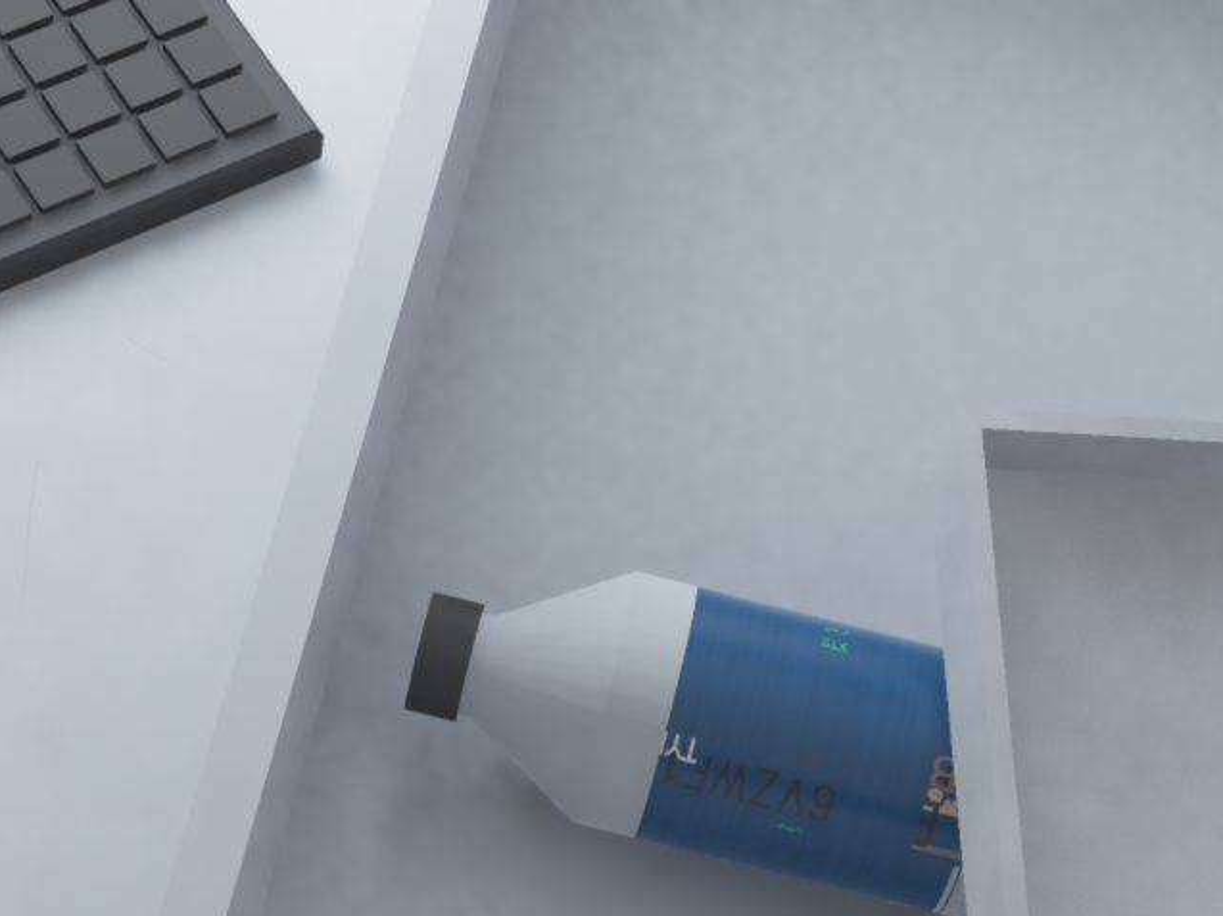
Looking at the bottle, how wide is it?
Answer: Around 62 mm
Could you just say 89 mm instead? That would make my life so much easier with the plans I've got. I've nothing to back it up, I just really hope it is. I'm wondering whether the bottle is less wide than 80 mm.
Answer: Yes
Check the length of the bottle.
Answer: Around 134 mm
